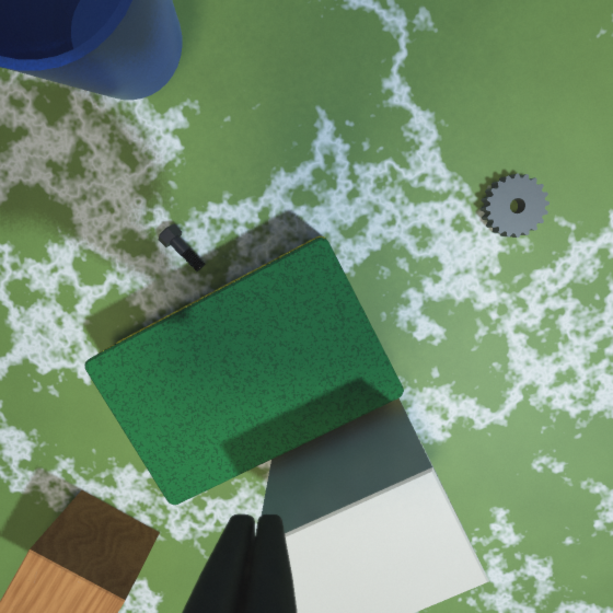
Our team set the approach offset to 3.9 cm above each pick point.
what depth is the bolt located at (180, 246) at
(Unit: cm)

21.2 centimeters

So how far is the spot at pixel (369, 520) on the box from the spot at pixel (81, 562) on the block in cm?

13.8 centimeters

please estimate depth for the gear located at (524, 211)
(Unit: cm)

20.6 centimeters

